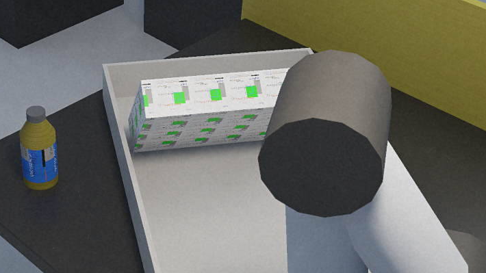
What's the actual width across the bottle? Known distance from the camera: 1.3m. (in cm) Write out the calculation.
Distance from the camera = 130.0 cm (given)
Endpoints: (20, 149), (55, 146)
Span in the image = √((55 - 20)² + (149 - 146)²) = 35 px
Focal length ≈ 810 px
True span = distance from the camera · span in the image / focal length = 130.0 · 35 / 810 = 5.6 cm
